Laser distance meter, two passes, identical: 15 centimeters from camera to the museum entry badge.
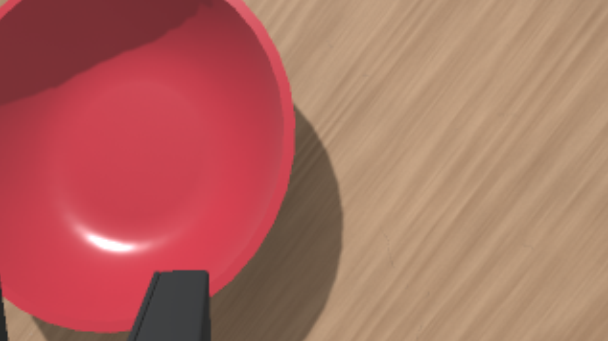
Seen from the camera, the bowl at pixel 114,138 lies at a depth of 20 centimeters.
